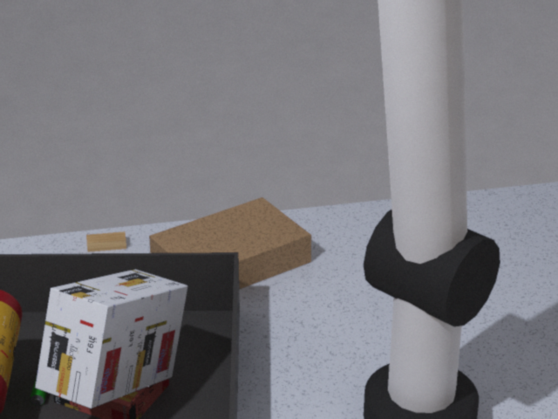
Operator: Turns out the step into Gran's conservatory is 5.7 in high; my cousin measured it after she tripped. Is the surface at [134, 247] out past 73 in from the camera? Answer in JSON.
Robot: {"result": false}
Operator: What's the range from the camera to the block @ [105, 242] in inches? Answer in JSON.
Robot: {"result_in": 55.5}
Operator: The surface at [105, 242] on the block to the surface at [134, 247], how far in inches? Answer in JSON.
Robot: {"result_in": 1.4}
